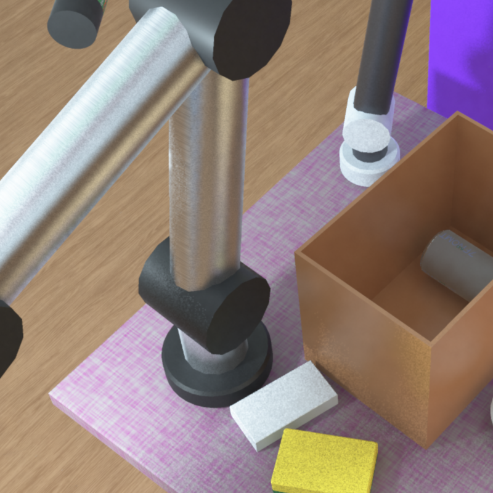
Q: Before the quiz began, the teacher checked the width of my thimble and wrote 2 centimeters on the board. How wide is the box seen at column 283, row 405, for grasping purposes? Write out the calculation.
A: Distance from the camera: about 138.6 cm
Edge pixels: (271, 383), (298, 427)
Size in the image = sqrt((298 - 271)^2 + (427 - 383)^2) = 52 px
Focal length: about 1130 px
True size = distance from the camera * size in the image / focal length = 138.6 * 52 / 1130 = 6.4 cm
